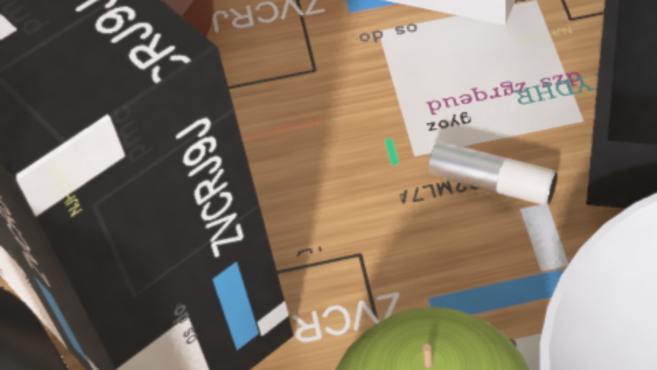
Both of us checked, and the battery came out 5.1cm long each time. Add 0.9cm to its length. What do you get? 6cm.
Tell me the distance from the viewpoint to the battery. Roughly 48.9cm.
